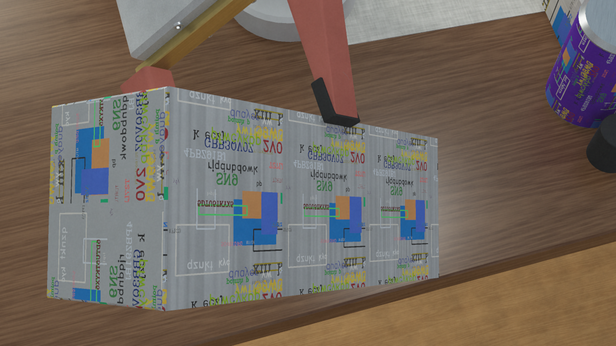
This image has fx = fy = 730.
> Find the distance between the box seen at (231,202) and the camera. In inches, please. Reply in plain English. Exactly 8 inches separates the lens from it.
The depth is 8 inches.
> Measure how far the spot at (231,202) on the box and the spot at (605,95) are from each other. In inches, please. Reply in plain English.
Straight line: 13.7 inches.
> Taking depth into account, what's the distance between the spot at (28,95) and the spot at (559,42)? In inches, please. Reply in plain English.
It comes to 15.5 inches.
